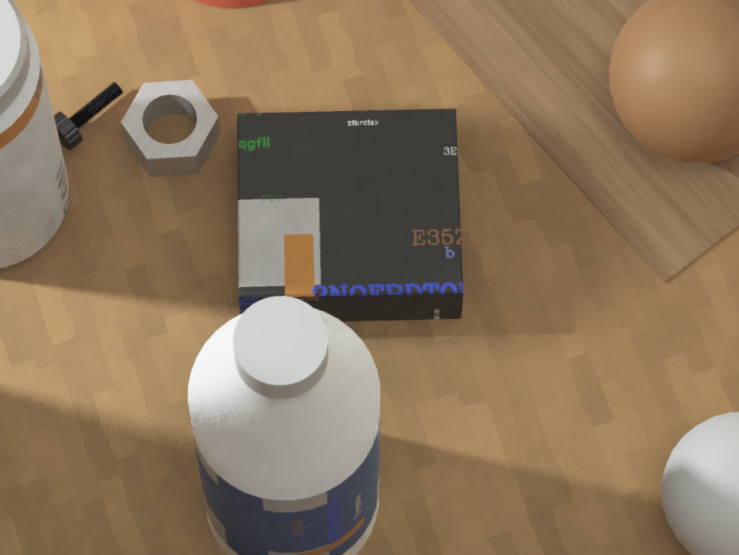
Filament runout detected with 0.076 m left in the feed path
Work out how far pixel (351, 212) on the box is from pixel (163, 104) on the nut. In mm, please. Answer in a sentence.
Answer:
Going straight from pixel (351, 212) on the box to pixel (163, 104) on the nut covers 92 mm.
